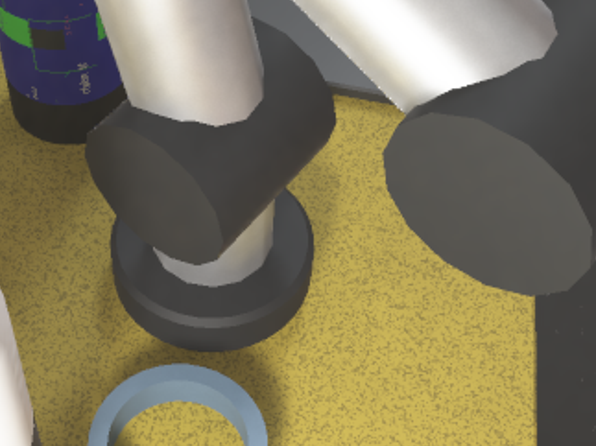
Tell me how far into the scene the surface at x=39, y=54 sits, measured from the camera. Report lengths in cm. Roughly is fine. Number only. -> 72
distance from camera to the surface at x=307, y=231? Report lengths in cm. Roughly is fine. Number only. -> 71
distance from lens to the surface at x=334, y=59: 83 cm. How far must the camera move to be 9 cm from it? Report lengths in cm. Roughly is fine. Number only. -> 74
